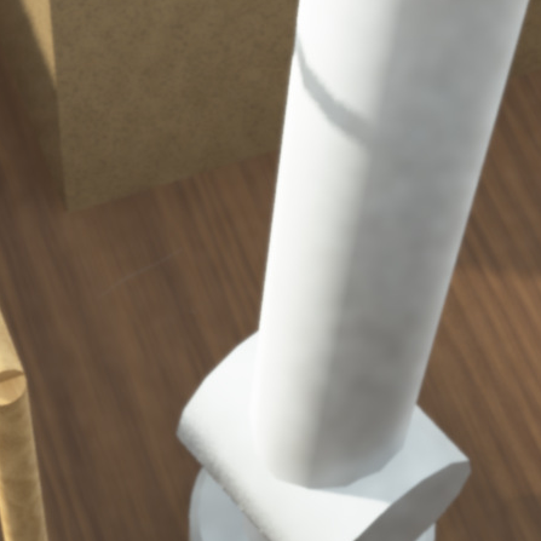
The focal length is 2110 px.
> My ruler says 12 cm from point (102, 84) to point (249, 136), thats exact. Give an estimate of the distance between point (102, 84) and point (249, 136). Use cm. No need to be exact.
12 cm.
